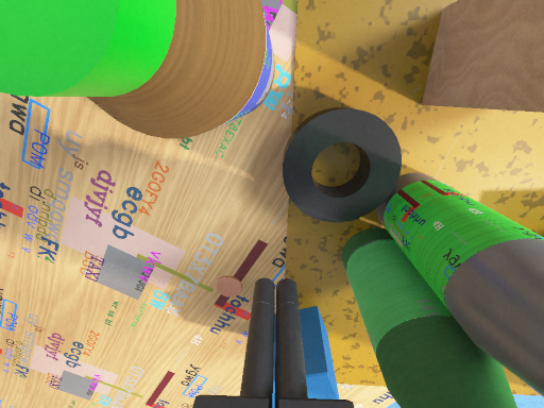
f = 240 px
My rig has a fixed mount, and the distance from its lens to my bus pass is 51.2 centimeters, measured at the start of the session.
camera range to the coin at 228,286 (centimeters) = 19.4
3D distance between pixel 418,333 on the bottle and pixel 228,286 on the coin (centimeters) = 13.8
